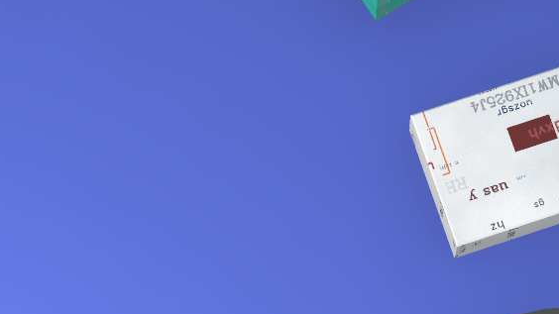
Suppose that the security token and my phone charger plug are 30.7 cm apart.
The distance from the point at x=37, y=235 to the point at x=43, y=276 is 2 cm.
